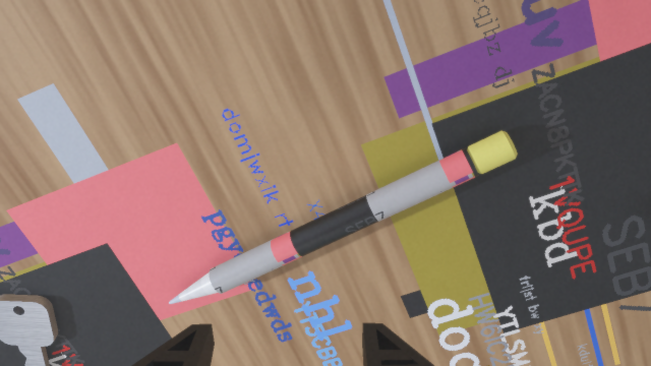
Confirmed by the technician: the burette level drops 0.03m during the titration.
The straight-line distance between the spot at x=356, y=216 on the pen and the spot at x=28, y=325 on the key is 0.127m.
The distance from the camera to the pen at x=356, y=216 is 0.17m.
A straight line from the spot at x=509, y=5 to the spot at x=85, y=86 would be 0.123m long.
